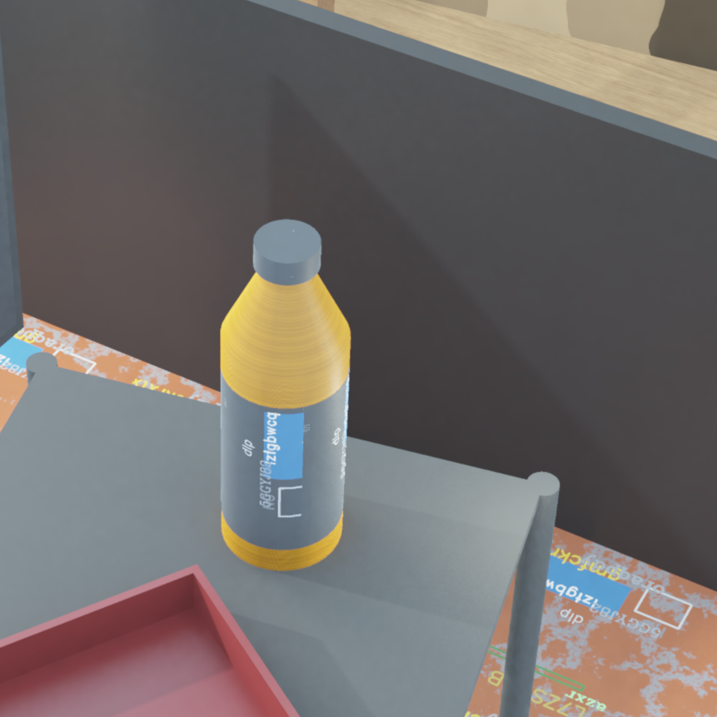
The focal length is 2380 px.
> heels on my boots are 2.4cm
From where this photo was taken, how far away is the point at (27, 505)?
118.4cm
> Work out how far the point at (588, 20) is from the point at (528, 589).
283.4cm
